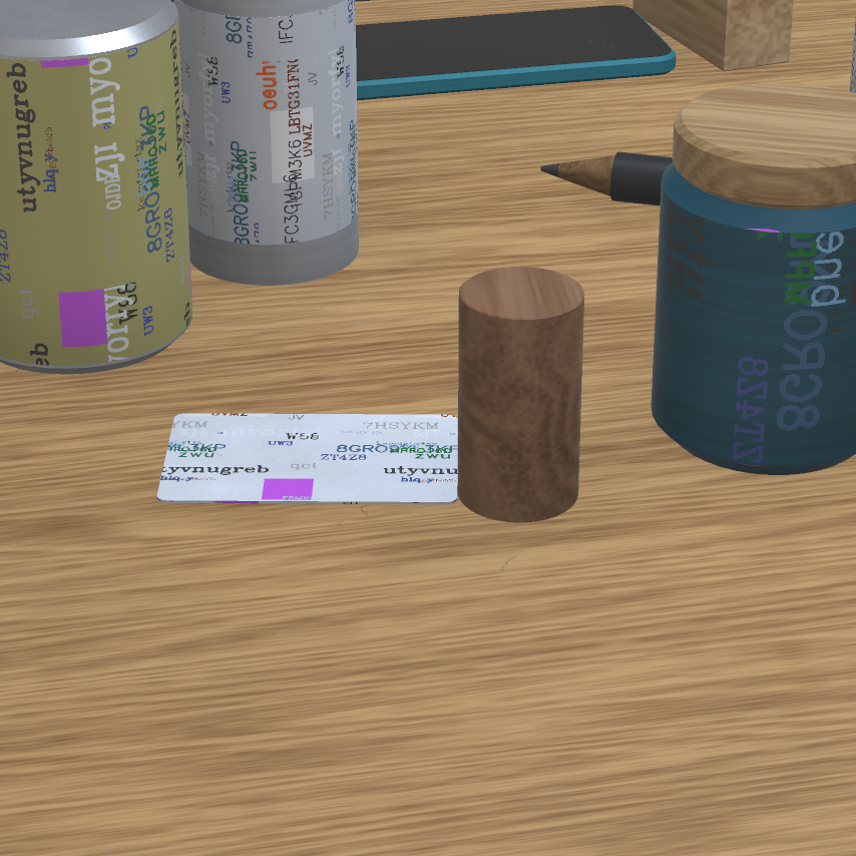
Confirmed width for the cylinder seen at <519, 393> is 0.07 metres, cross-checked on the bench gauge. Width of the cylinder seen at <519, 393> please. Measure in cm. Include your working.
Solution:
True size = 7.0 cm, as given
There's nothing to calculate: the width is 7.0 cm.
